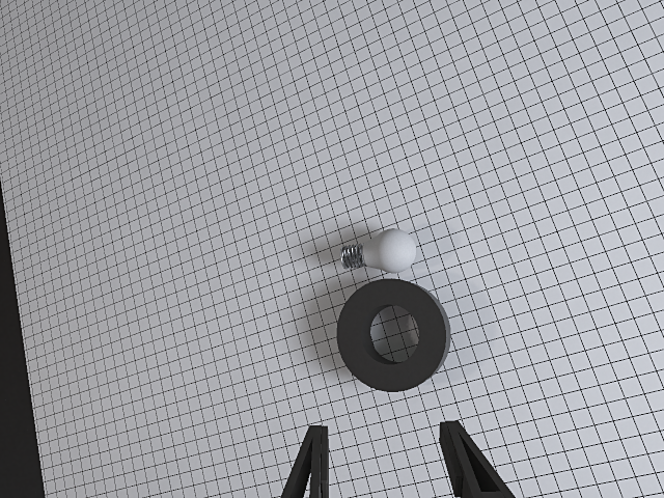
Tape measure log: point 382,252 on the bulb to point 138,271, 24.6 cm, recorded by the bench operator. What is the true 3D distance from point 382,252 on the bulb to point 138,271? 24.6 cm
